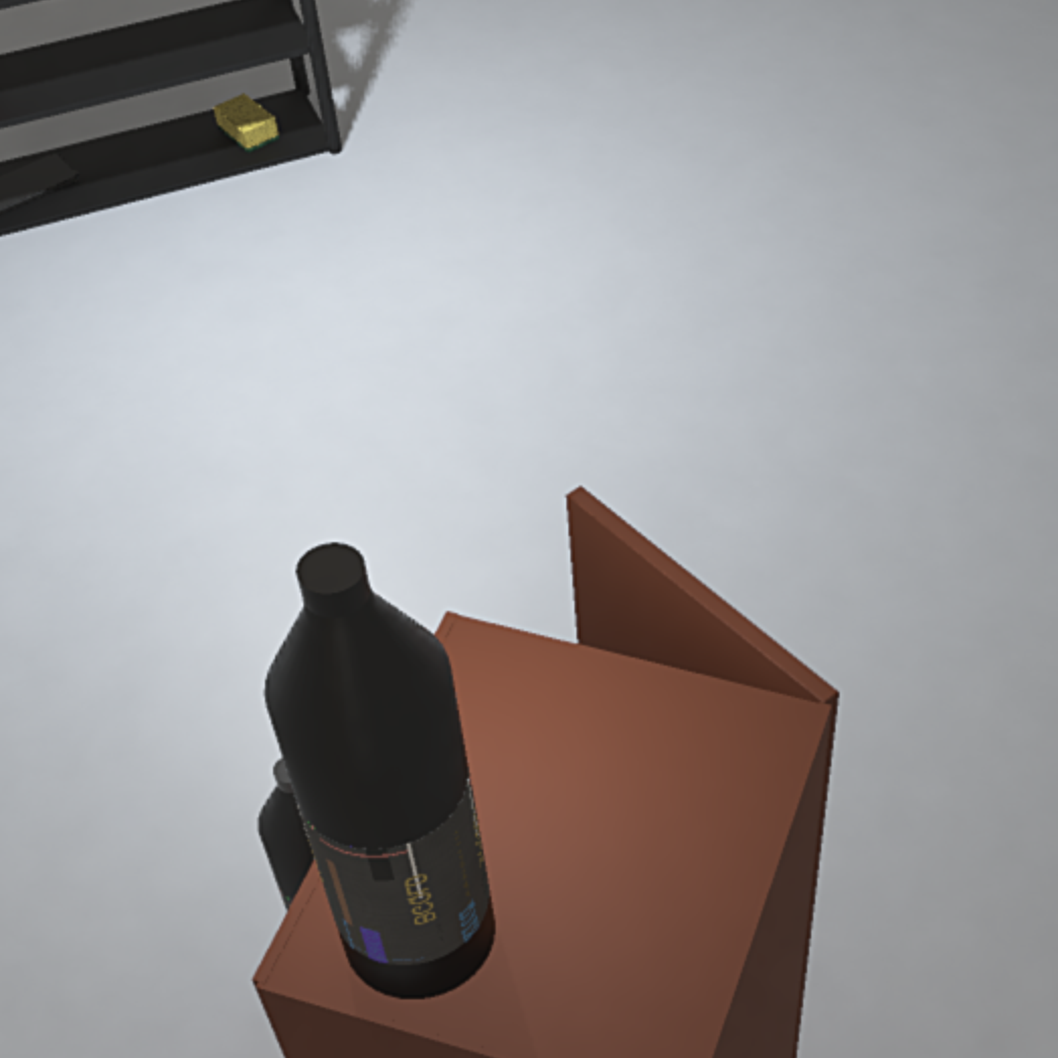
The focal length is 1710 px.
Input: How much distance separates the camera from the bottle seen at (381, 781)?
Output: 31.5 inches
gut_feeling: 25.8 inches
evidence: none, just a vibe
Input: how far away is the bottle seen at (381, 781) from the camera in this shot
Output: 31.5 inches
